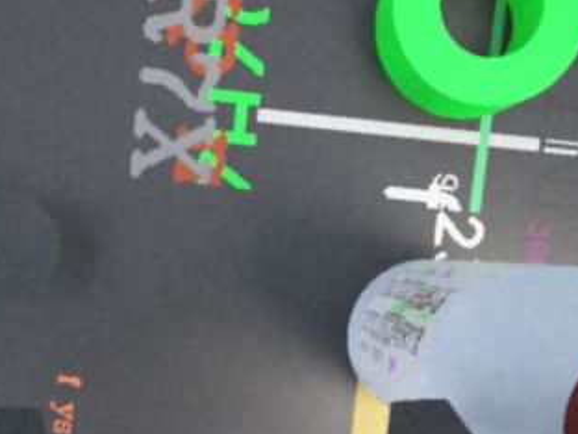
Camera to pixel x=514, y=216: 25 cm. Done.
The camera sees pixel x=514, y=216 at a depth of 25 cm.
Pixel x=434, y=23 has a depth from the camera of 22.7 cm.
